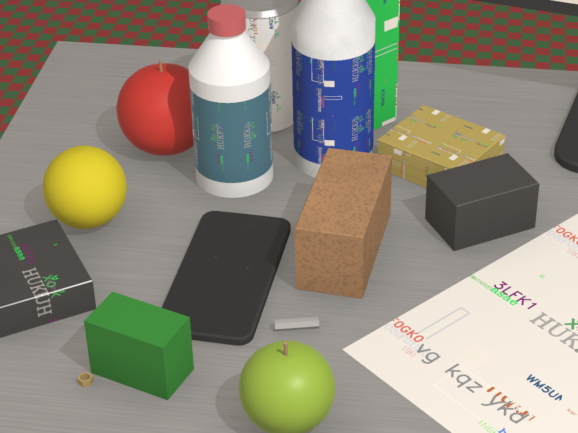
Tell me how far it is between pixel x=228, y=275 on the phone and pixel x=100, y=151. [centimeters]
Close to 14.7 centimetres.
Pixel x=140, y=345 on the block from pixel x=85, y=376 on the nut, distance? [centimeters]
It's about 6.2 centimetres.
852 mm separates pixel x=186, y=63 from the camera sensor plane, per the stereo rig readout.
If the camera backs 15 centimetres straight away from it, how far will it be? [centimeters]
Going by the figure you gave, it's 100.2 centimetres.
